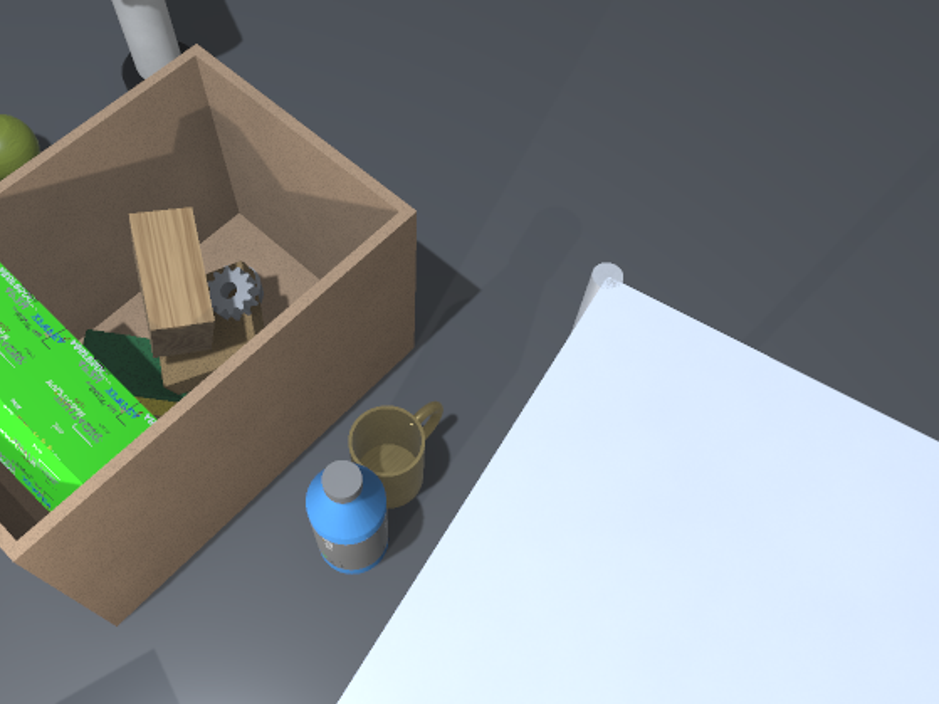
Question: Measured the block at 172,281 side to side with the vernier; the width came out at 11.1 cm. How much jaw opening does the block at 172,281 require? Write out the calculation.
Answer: True span = 11.1 cm, as given
No estimate is needed, so the answer is 11.1 cm.
